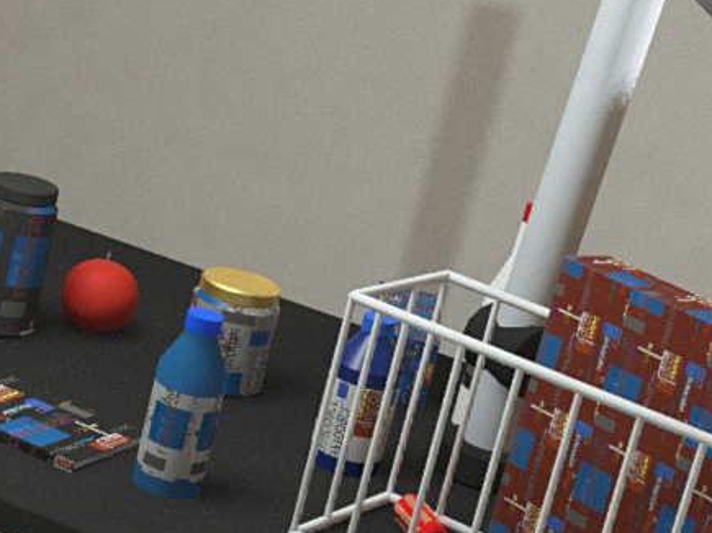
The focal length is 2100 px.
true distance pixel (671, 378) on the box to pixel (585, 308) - 0.3 feet
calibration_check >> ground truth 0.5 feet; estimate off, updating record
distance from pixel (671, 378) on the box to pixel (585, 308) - 0.5 feet
